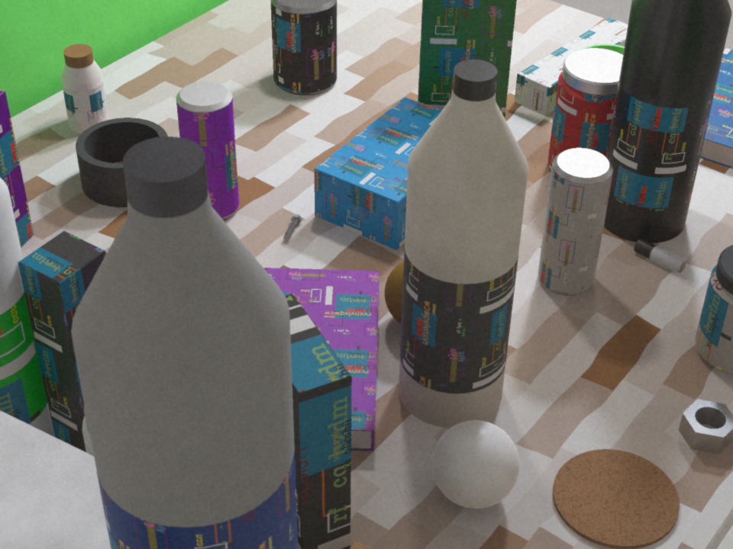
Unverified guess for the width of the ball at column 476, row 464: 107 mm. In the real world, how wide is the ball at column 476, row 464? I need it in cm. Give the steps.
Depth ≈ 92.9 cm
Opposite edges: (432, 464), (518, 464)
Apparent size = 518 − 432 = 86 px
Focal length ≈ 1240 px
True size = depth × apparent size / focal length = 92.9 × 86 / 1240 = 6.4 cm
